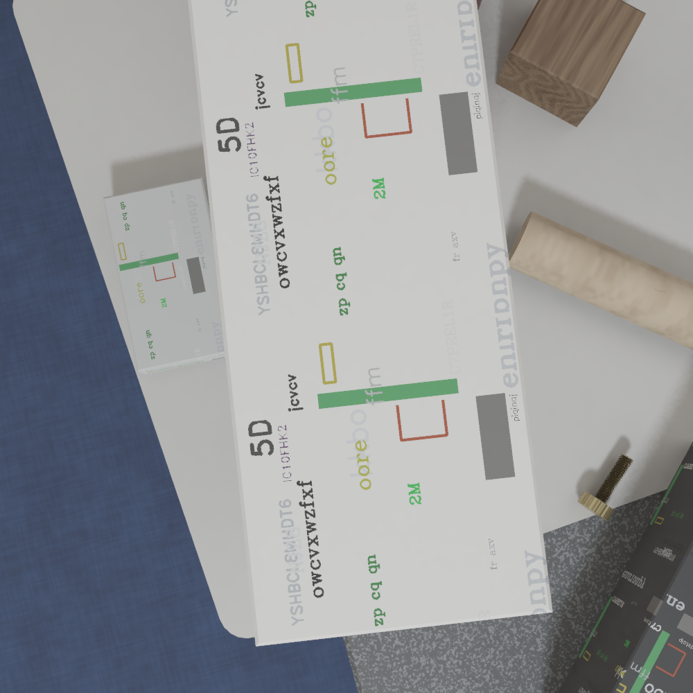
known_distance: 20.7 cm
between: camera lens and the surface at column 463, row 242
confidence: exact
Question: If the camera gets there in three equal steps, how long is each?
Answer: 6.9 cm.

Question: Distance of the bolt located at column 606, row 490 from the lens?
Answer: ~41.3 cm.

